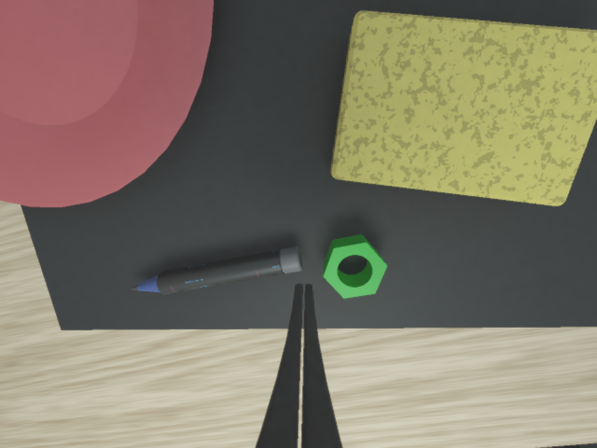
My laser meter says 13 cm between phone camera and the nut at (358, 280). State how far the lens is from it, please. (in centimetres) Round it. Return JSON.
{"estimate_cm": 13}

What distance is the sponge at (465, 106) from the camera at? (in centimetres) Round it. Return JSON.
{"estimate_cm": 10}

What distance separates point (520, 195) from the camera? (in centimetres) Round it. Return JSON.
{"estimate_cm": 10}

